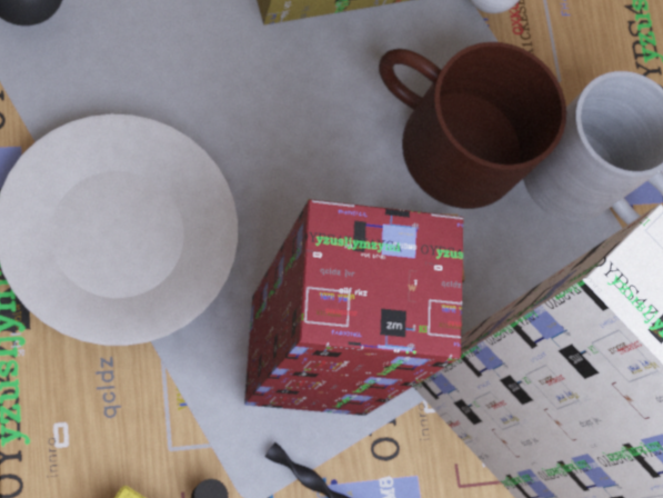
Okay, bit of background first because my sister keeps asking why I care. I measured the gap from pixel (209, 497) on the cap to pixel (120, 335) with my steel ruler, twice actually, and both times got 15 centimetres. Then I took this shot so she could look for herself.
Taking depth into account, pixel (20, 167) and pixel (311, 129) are 26 centimetres apart.
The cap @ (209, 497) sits 93 centimetres from the camera.
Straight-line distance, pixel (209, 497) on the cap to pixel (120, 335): 15 centimetres.
